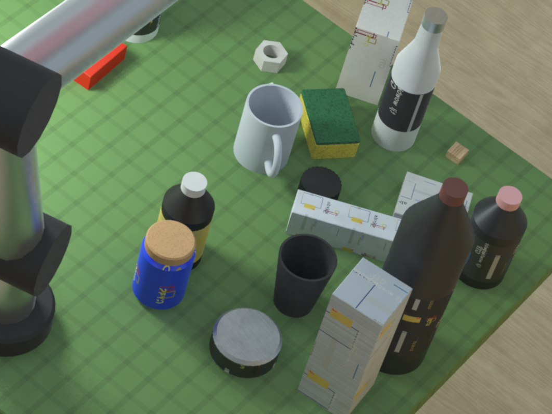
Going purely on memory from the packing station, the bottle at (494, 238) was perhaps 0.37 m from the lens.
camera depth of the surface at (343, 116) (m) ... 2.82
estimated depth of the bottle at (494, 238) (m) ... 2.65
